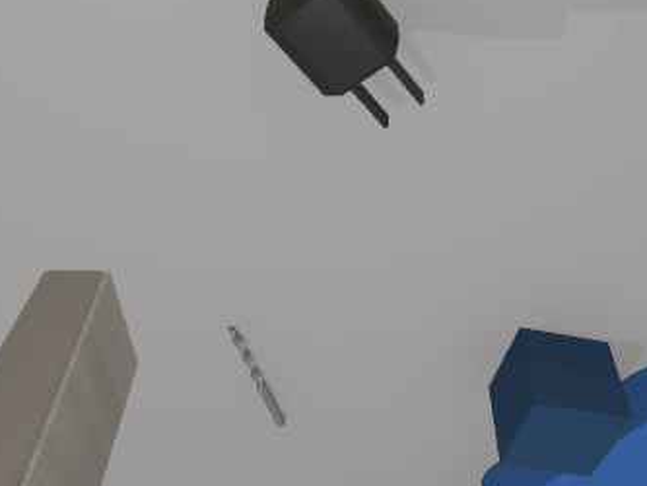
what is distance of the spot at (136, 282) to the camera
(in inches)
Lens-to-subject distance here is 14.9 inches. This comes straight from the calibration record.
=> 14.9
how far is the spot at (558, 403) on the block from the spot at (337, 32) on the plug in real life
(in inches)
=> 8.3
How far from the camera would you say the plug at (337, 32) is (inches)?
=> 9.9
